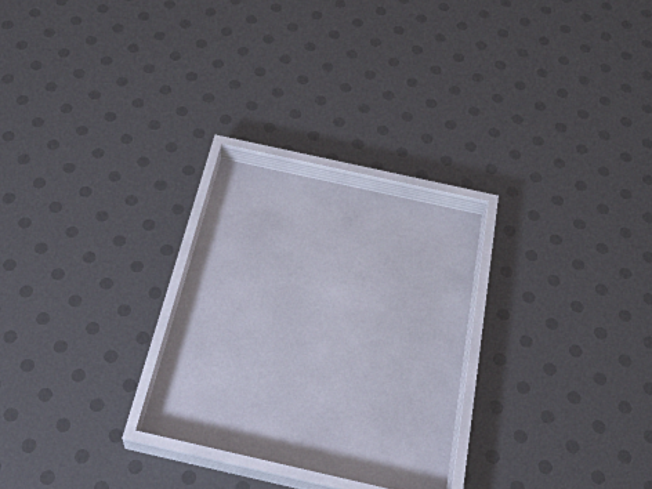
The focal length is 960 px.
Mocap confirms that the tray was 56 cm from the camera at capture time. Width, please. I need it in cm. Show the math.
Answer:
Distance ≈ 56.0 cm, as given
Edges: (168, 289), (476, 360)
Apparent size = √((476 - 168)² + (360 - 289)²) = 316 px
True size = distance × apparent size / focal length = 56.0 × 316 / 960 = 18.4 cm
